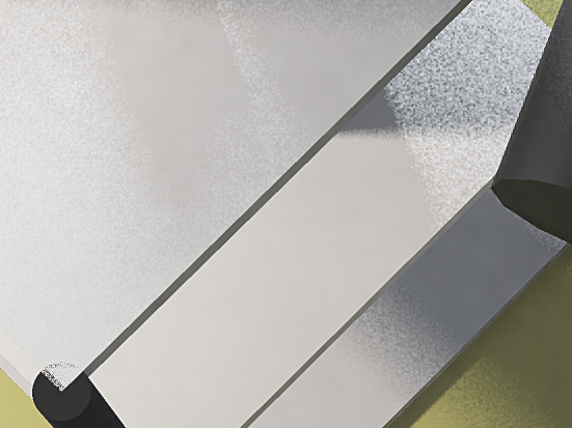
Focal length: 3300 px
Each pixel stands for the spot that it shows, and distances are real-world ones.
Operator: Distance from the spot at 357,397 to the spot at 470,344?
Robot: Roughly 2.8 inches.
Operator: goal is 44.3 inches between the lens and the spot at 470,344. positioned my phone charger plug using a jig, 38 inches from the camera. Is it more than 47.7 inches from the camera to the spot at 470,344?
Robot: Yes
